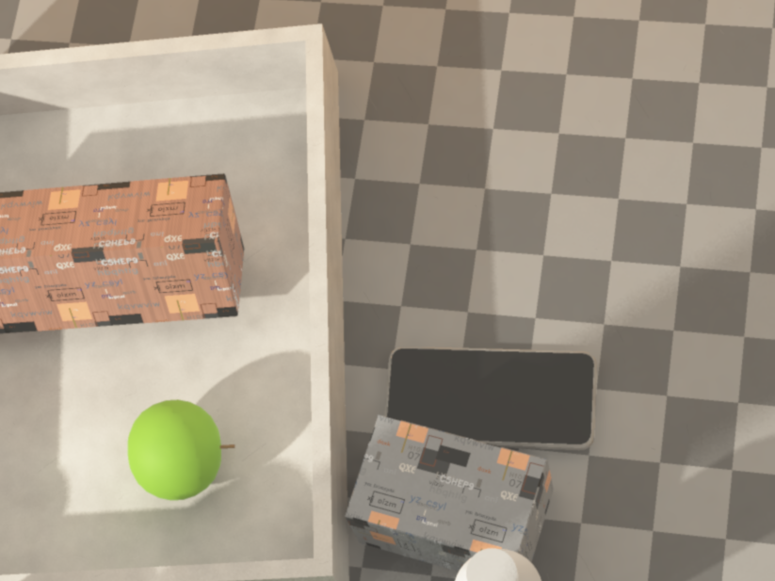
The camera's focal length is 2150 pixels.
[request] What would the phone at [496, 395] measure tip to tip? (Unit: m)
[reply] Roughly 0.14 m
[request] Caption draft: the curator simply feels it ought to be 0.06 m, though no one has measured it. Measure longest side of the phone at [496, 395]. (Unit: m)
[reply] Roughly 0.14 m
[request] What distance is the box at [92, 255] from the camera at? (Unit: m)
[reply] Roughly 1.47 m
